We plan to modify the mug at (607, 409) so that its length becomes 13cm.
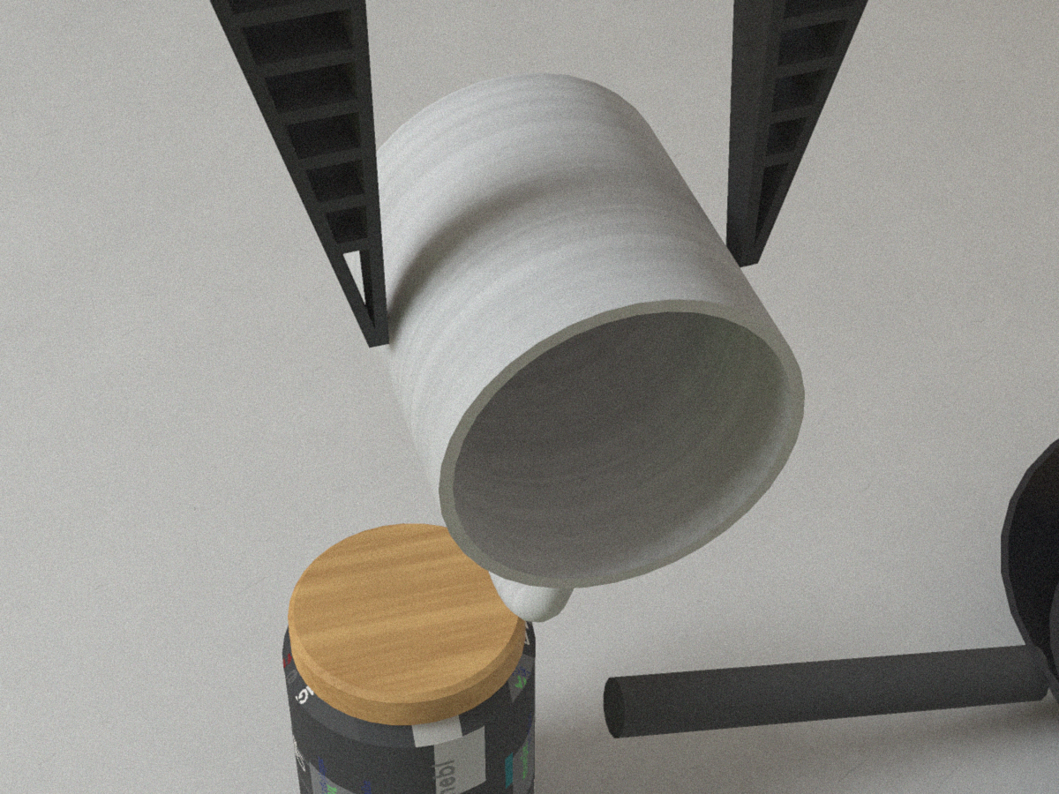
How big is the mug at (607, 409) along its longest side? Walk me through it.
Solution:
Distance from the camera ≈ 40.9 cm
Edge pixels: (459, 90), (675, 561)
Size in pixels = √((675 − 459)² + (561 − 90)²) = 518 px
Focal length ≈ 1860 px
Physical size = distance from the camera × size in pixels / focal length = 40.9 × 518 / 1860 = 11.4 cm
